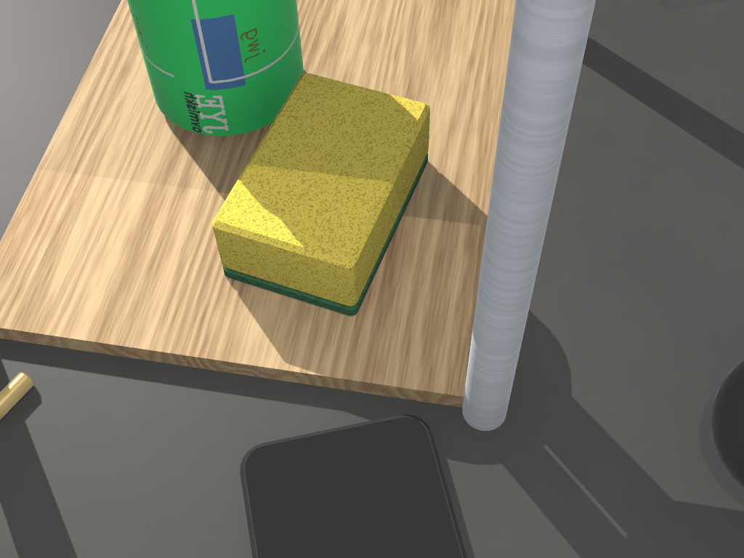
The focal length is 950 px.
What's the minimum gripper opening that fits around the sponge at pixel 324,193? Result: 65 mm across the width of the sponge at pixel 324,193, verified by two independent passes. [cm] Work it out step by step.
Real size = 6.5 cm (your figure)
Answer: 6.5 cm
